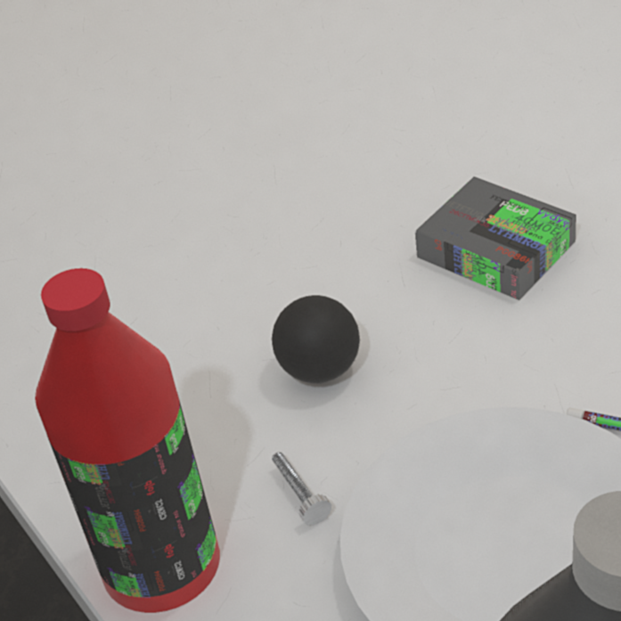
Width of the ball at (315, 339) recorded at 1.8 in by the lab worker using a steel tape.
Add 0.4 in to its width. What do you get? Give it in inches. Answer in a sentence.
That would be 2.2 in.
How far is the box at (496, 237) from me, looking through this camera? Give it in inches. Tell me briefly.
29.6 in.
